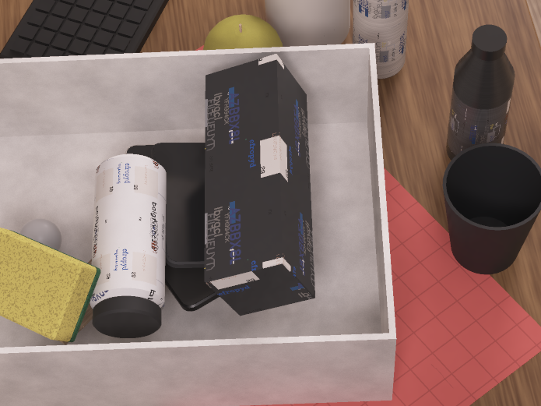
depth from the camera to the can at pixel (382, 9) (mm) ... 1312
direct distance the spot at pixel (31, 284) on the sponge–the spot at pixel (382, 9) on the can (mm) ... 417
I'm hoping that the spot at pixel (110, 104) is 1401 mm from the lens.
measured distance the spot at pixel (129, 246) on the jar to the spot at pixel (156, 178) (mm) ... 77
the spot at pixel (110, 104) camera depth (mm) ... 1343
